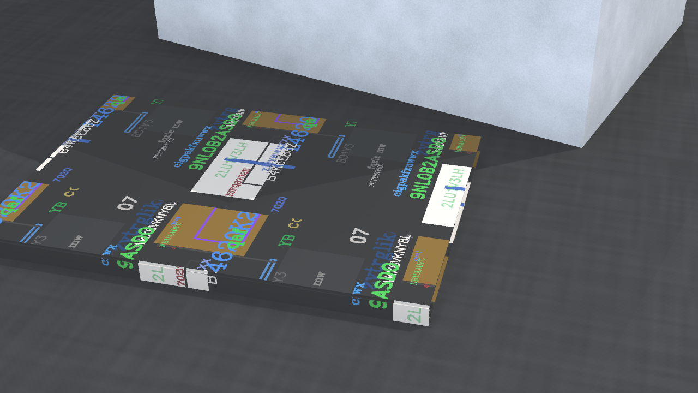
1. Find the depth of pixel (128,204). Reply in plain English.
The distance between the lens and pixel (128,204) is 46 cm.
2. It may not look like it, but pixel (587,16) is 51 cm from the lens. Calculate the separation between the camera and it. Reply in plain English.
The depth of pixel (587,16) is 51 cm.
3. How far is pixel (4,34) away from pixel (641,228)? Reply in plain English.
Measured in 3D, the distance from pixel (4,34) to pixel (641,228) is 47 cm.
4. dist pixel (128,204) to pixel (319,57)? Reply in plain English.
Measured point to point, pixel (128,204) and pixel (319,57) are 19 cm apart.
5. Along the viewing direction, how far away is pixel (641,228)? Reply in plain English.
In camera coordinates, pixel (641,228) has a depth of 48 cm.
